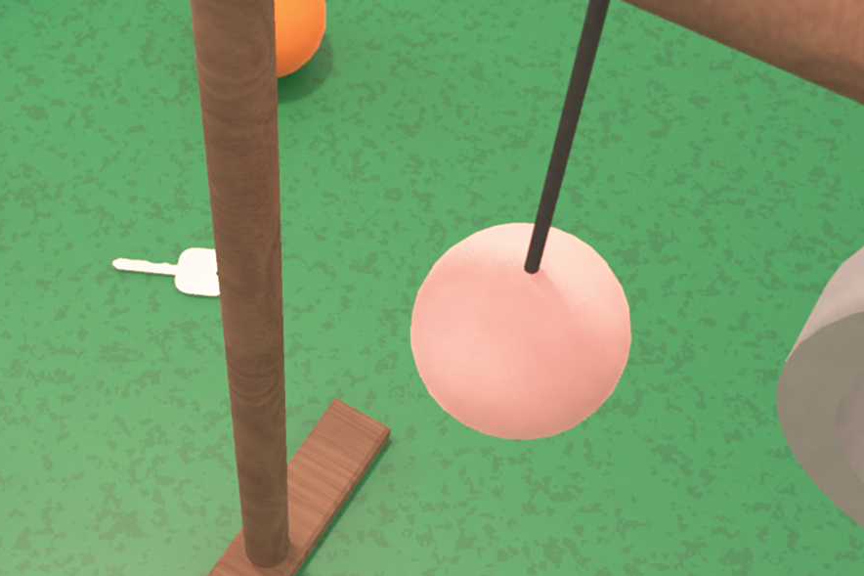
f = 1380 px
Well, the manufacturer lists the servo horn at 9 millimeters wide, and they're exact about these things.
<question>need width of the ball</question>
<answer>about 53 millimeters</answer>
